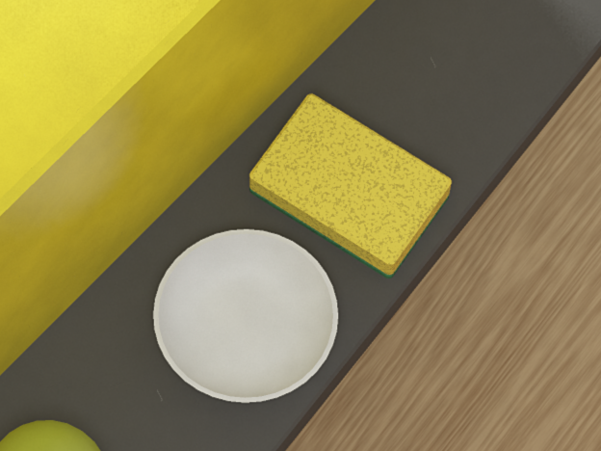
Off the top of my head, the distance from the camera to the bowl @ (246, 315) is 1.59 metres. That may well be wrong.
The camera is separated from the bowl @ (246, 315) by 1.89 metres.
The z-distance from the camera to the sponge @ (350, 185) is 1.9 metres.
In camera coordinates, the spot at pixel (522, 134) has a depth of 1.95 metres.
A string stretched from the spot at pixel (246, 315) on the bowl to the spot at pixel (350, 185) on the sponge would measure 0.1 metres.
